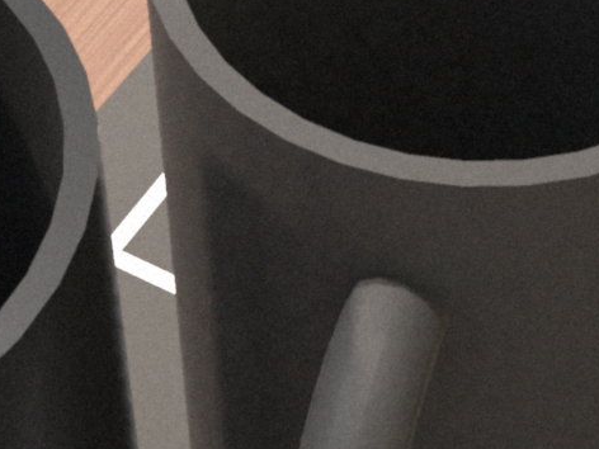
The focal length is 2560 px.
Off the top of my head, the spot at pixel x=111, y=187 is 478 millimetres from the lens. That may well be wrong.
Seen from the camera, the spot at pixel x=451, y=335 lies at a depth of 249 millimetres.
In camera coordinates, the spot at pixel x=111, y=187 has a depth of 366 millimetres.
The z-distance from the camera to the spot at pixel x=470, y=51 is 309 millimetres.
